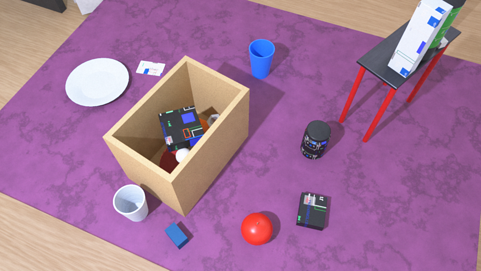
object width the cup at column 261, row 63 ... 7 cm
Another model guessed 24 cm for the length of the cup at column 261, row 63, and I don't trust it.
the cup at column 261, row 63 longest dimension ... 12 cm
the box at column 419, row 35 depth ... 74 cm
